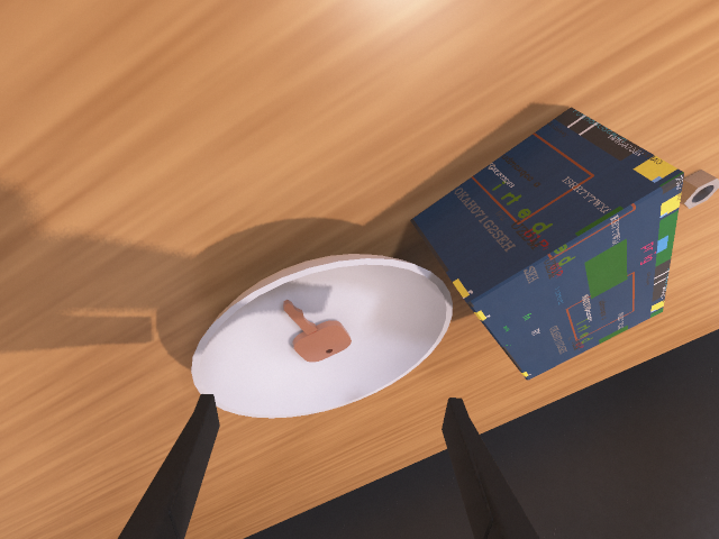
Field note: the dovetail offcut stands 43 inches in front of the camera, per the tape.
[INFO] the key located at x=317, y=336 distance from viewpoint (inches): 7.4
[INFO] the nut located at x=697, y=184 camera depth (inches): 8.1
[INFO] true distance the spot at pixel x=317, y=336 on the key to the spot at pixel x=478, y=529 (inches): 4.1
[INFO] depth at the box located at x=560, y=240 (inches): 5
